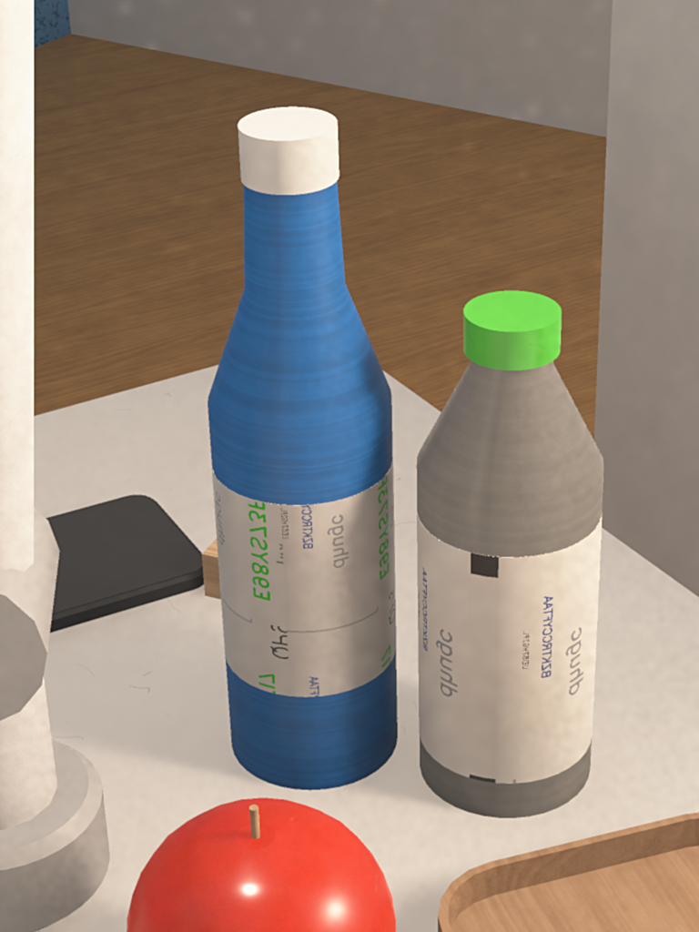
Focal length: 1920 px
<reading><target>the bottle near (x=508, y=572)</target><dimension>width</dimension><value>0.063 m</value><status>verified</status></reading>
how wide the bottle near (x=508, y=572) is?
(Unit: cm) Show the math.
True span = 6.3 cm (from the question)
There's nothing to calculate: the width is 6.3 cm.
